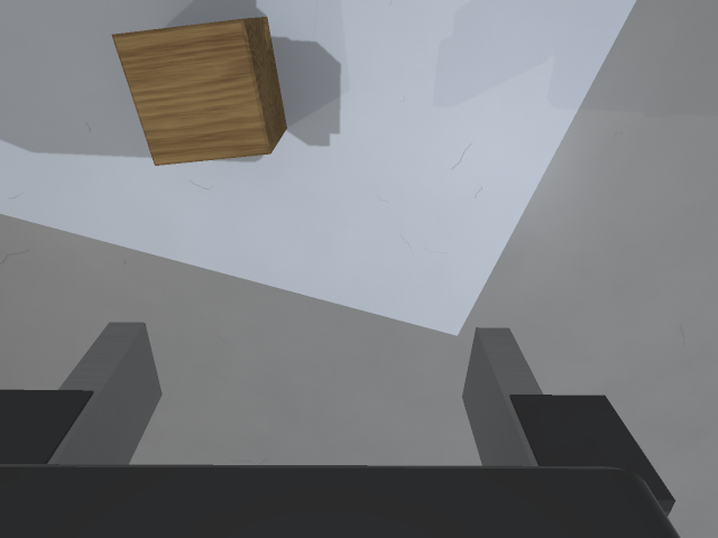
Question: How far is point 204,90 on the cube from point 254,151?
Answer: About 2.4 cm

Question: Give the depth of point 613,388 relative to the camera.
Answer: About 26.8 cm

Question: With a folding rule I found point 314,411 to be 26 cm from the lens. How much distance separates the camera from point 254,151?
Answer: About 14.8 cm

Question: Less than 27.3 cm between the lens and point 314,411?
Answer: Yes

